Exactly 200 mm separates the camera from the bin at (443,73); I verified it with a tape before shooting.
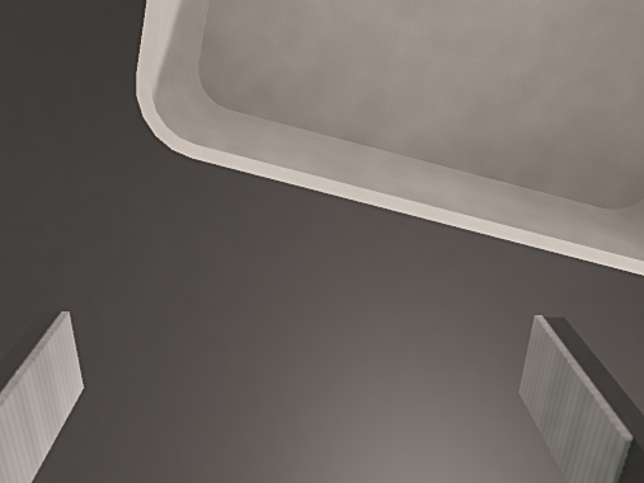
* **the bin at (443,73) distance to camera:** 200 mm
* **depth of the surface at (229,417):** 264 mm
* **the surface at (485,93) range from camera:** 203 mm
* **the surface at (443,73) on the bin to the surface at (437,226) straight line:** 61 mm
